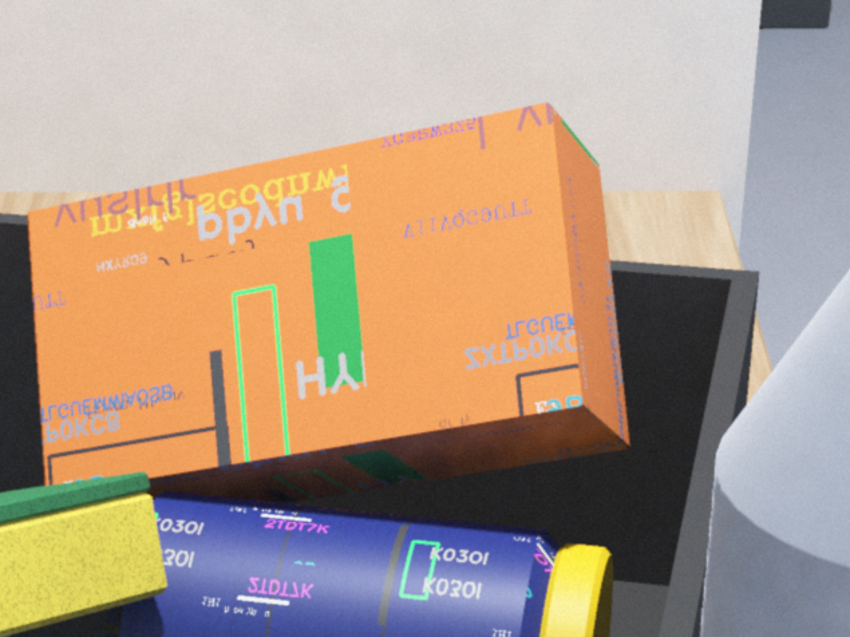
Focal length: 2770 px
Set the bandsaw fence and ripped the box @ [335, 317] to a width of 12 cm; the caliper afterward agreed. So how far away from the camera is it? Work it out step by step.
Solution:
True size ≈ 12.0 cm (from the question)
Endpoints: (295, 156), (349, 492)
Apparent size = √((349 - 295)² + (492 - 156)²) = 340 px
Depth = focal length · true size / apparent size = 2770 · 12.0 / 340 = 97.8 cm
